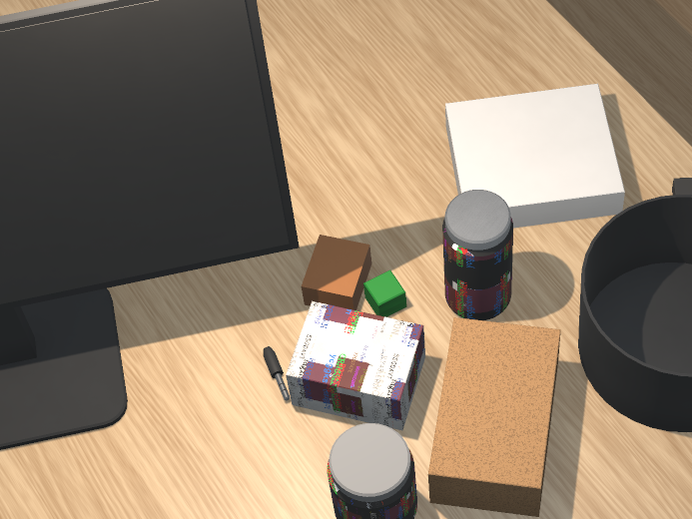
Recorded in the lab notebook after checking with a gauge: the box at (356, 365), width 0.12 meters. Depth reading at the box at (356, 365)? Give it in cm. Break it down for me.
Real size: about 12.0 cm (from the question)
Edges: (294, 350), (418, 379)
Size in the image = sqrt((418 - 294)^2 + (379 - 350)^2) = 127 px
Focal length: about 1630 px
Distance = focal length * real size / size in the image = 1630 * 12.0 / 127 = 154.0 cm
